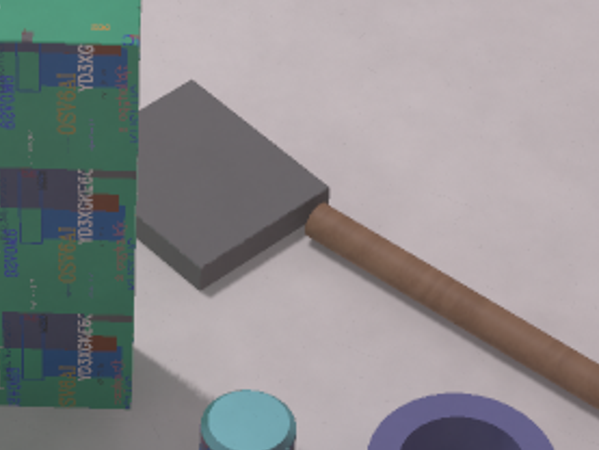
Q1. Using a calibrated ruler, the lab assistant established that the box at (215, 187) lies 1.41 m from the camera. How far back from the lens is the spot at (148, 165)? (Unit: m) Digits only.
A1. 1.42

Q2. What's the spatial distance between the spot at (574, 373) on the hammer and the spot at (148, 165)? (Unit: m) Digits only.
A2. 0.24

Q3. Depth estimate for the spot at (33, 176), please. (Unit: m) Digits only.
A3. 1.22

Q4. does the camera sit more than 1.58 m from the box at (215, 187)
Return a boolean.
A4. false

